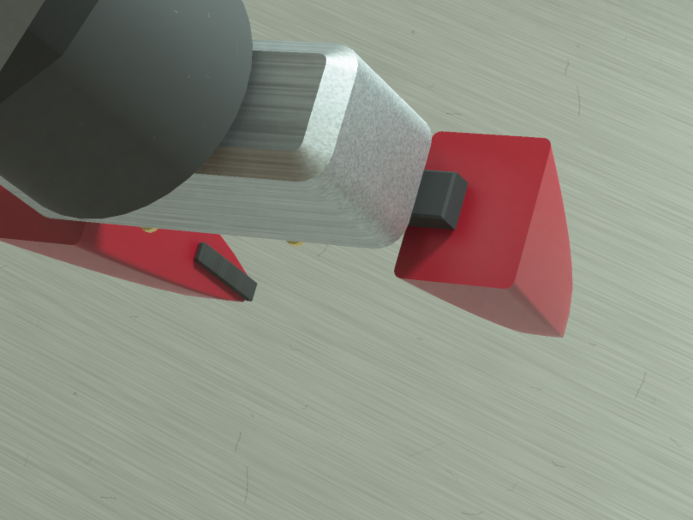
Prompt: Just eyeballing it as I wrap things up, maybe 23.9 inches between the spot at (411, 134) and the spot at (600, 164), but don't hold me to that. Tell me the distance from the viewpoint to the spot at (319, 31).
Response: 41.4 inches

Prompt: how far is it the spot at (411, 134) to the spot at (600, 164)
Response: 20.4 inches

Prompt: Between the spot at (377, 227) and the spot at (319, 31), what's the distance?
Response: 23 inches

